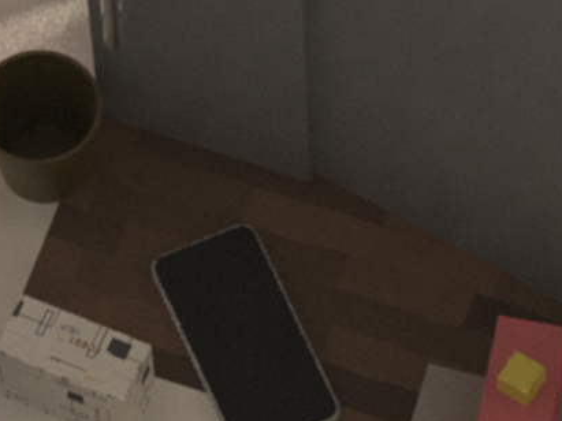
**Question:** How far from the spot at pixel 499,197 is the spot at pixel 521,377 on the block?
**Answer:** Around 0.14 meters

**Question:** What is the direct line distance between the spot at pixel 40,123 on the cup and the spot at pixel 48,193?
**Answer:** Around 0.06 meters

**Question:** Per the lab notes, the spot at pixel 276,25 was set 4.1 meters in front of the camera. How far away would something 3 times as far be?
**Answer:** 12.3 meters

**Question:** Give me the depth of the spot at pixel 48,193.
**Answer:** Around 4.27 meters

